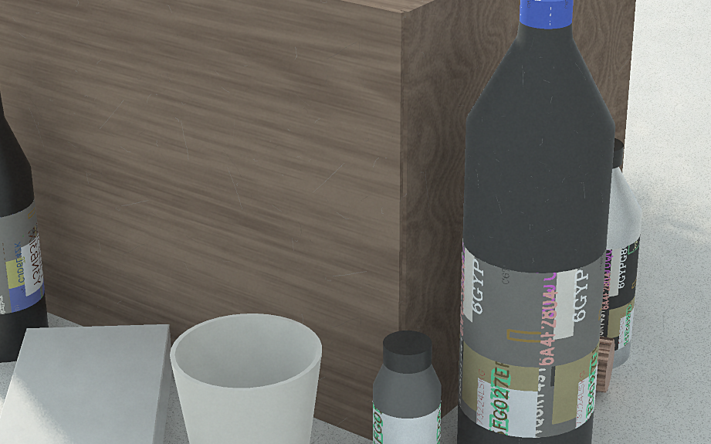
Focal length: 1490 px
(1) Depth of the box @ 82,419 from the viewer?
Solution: 37.5 inches
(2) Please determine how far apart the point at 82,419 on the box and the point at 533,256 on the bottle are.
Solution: 12.1 inches
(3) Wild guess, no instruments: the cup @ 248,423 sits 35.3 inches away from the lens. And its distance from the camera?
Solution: 34.3 inches
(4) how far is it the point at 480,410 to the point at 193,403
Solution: 7.1 inches
